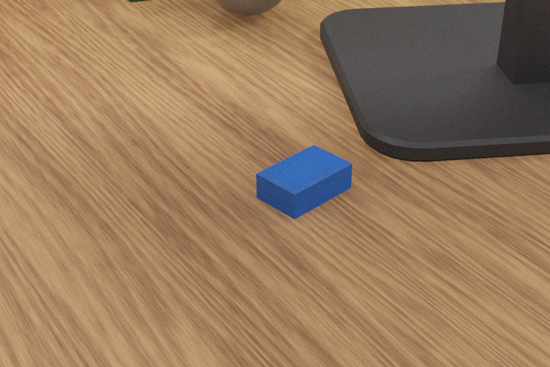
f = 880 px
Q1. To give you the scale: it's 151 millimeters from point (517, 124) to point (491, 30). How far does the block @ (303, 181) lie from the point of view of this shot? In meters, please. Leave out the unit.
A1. 0.466

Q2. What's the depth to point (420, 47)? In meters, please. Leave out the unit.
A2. 0.632

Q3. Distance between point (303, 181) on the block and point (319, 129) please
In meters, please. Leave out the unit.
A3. 0.095

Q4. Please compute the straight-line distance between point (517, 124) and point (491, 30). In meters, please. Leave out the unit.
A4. 0.151

